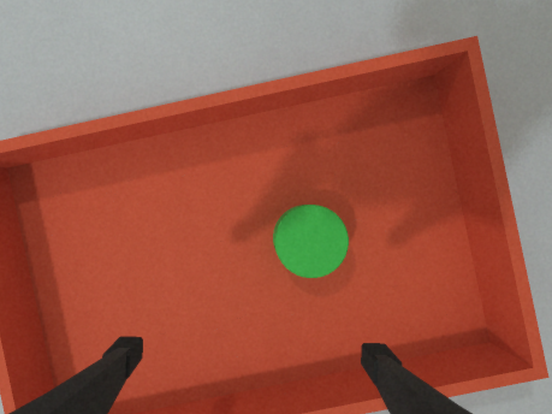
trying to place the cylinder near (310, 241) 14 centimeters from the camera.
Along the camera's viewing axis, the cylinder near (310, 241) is 19.9 centimeters out.
